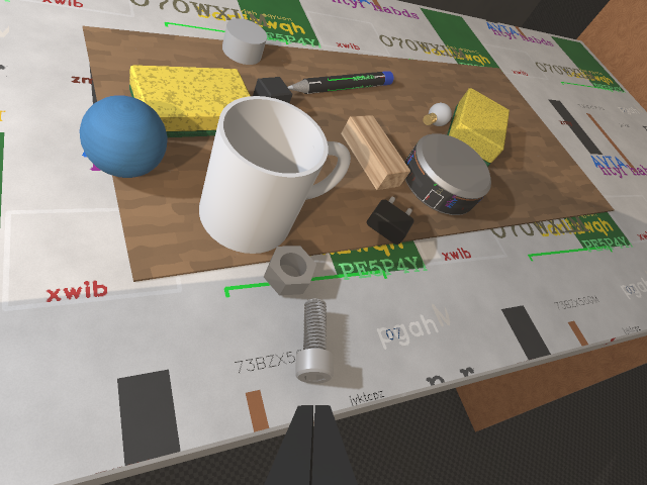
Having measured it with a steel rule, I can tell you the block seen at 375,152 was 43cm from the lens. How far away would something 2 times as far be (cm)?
86

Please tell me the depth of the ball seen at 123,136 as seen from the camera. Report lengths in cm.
30.2

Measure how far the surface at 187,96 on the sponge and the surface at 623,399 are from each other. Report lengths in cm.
170.7

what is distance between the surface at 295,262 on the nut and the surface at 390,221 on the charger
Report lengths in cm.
9.6

